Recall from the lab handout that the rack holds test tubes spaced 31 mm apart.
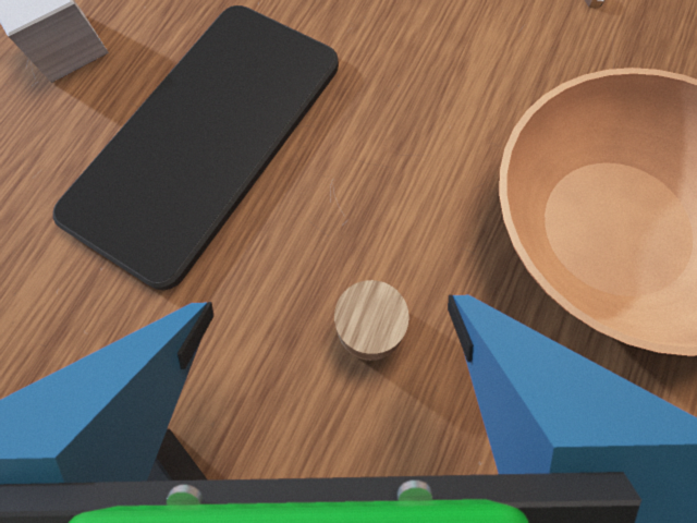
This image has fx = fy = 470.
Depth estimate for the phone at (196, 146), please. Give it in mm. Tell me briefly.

The range from the camera to the phone at (196, 146) is 226 mm.

